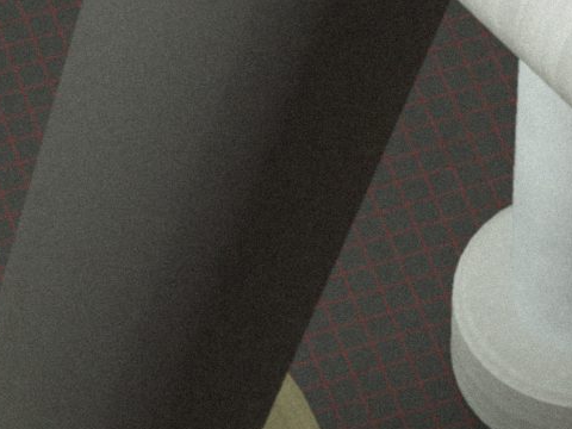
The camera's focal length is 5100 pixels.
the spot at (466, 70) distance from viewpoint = 59.3 inches
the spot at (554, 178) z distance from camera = 53 inches
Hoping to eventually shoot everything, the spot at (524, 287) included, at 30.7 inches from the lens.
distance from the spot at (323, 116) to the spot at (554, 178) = 14.4 inches
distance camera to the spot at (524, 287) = 55 inches
